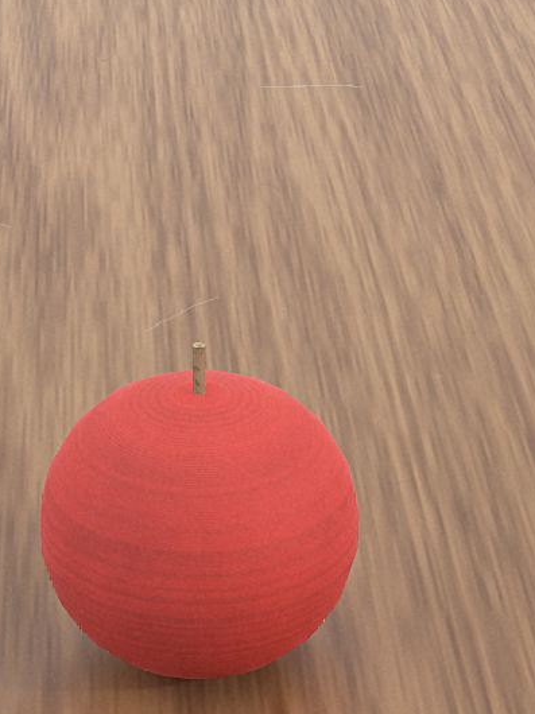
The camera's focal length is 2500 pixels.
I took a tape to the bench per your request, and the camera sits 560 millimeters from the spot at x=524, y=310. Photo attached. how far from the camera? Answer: From what you told me, 560 millimeters.
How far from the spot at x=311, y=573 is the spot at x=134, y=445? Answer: Straight line: 36 millimeters.
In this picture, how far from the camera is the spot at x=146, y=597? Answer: Depth: 400 millimeters.
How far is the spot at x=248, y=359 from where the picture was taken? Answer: The depth is 537 millimeters.
